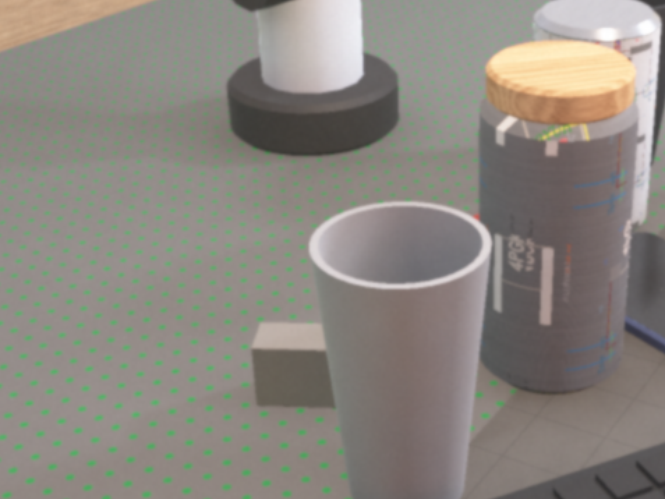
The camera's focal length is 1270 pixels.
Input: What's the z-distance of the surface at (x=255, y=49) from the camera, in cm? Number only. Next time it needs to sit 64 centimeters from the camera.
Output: 98.7
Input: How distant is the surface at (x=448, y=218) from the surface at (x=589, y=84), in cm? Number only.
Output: 8
